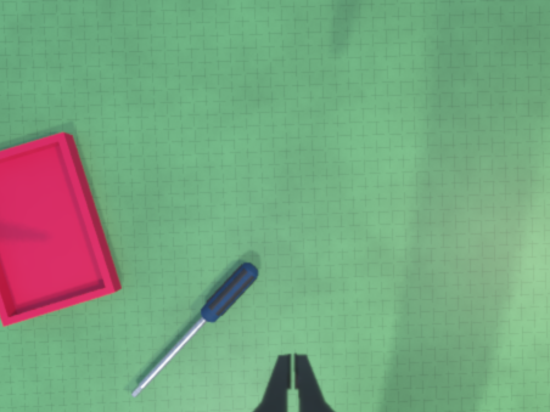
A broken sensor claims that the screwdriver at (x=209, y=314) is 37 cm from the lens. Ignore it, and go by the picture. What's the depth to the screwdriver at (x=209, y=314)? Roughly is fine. 30 cm
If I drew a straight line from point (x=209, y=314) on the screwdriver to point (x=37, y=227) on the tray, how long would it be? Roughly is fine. 15 cm
